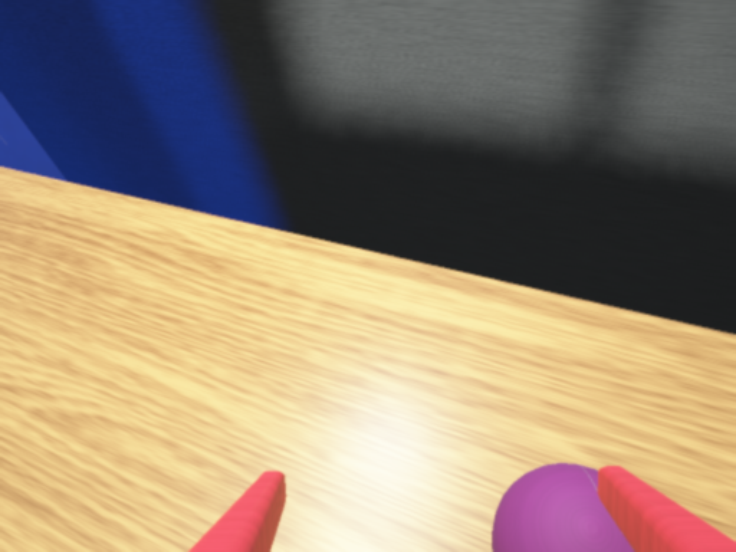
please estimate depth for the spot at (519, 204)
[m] The camera is 0.597 metres from the spot at (519, 204).
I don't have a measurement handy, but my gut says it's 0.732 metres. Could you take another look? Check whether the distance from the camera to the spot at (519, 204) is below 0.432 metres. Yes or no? no
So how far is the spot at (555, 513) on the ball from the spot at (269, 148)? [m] It's about 0.637 metres.
